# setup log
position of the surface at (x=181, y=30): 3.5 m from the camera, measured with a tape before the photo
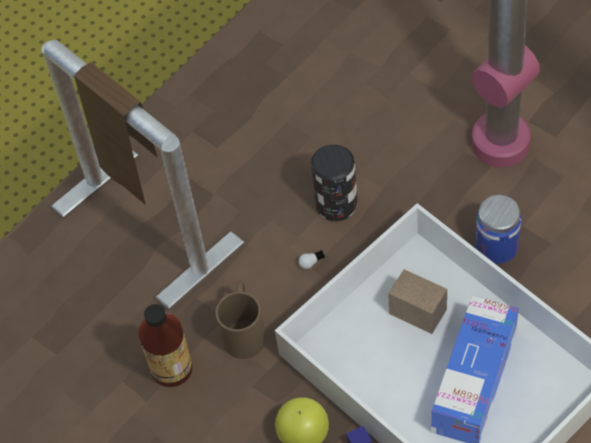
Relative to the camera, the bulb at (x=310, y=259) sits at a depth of 2.4 m.
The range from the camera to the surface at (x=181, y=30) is 3.5 m.
